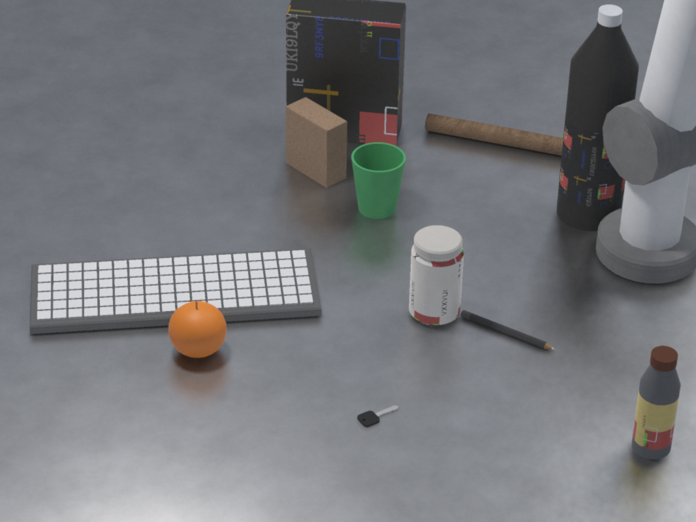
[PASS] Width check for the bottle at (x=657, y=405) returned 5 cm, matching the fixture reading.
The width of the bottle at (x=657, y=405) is 5 cm.
